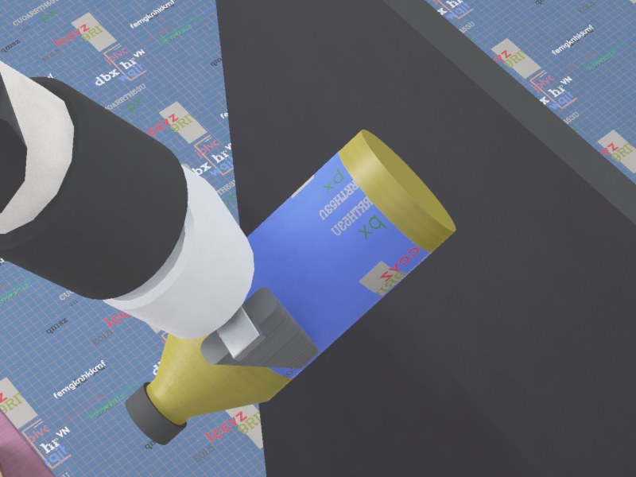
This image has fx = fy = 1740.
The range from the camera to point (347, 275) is 0.813 meters.
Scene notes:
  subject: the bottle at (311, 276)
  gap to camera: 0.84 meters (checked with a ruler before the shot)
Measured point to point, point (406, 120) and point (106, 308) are 1.153 meters apart.
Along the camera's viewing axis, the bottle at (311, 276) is 0.84 meters out.
